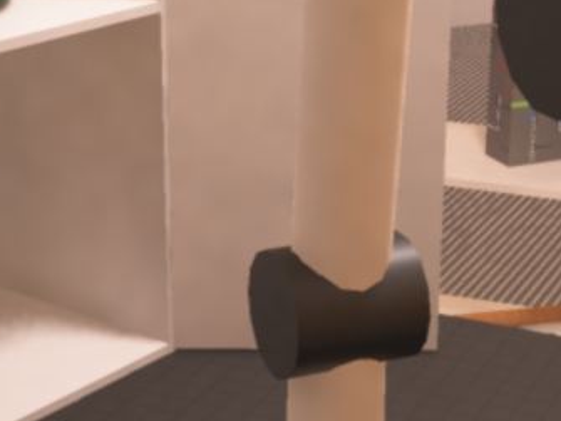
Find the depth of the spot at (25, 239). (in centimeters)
118.6 centimeters
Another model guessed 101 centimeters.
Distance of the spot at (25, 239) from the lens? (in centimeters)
118.6 centimeters
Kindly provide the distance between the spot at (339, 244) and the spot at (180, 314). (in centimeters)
41.6 centimeters
